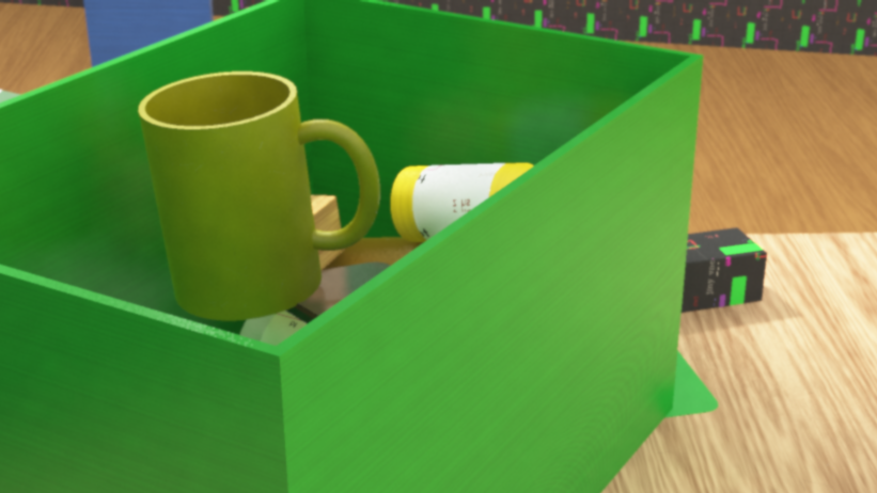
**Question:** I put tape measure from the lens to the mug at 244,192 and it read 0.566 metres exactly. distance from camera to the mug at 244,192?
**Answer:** The camera is 0.566 metres from the mug at 244,192.

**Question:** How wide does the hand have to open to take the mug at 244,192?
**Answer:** 0.09 metres wide.

